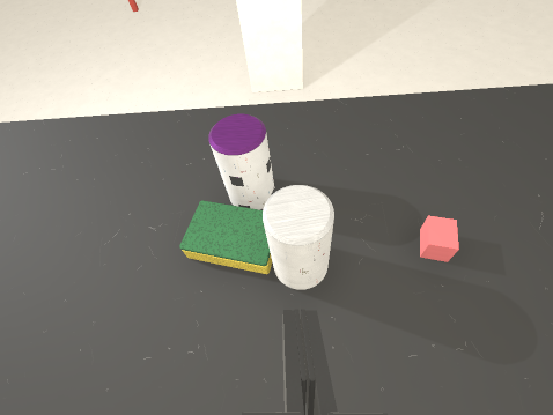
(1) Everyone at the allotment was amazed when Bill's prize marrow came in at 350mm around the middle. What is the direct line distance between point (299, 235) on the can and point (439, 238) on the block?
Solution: 183mm
